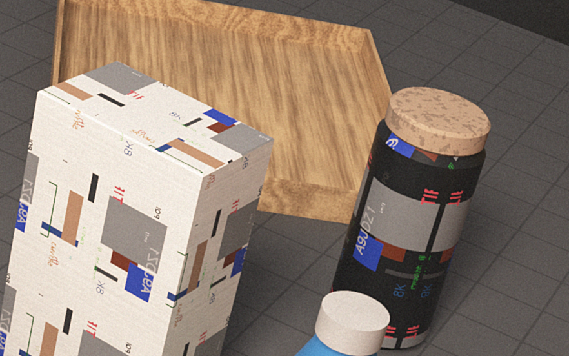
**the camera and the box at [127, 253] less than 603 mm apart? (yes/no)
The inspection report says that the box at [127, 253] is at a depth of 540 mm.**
yes

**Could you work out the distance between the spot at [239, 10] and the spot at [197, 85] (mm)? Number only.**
89

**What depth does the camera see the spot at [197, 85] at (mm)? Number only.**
857

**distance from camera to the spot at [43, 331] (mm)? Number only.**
574

